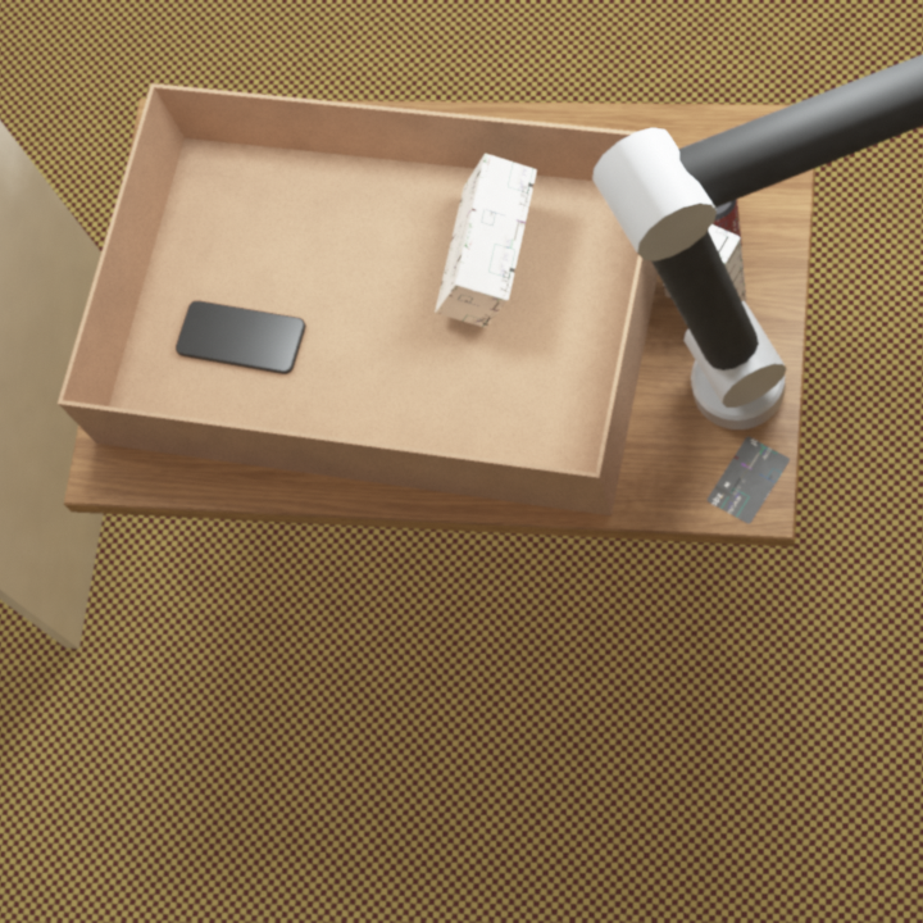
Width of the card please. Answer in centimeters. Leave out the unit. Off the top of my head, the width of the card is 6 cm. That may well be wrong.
5

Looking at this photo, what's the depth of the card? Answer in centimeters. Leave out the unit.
214

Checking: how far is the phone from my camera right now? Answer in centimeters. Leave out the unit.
228

